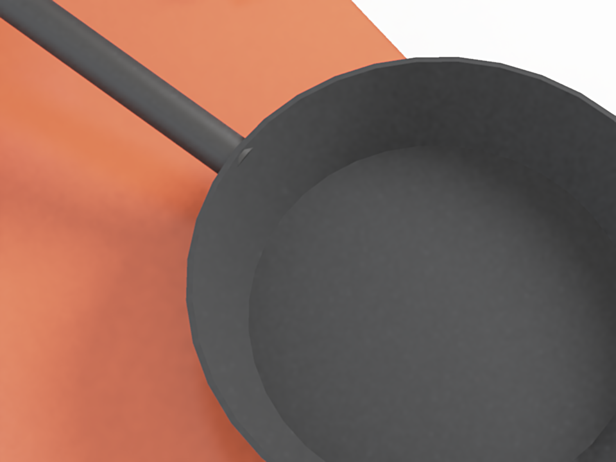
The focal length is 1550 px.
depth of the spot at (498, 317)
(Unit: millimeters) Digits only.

741

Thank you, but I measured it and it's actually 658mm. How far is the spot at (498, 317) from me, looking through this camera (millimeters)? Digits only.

658

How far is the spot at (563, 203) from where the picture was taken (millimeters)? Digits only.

682

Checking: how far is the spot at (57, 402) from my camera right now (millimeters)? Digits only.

645

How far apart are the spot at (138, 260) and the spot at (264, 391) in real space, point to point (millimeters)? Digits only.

84

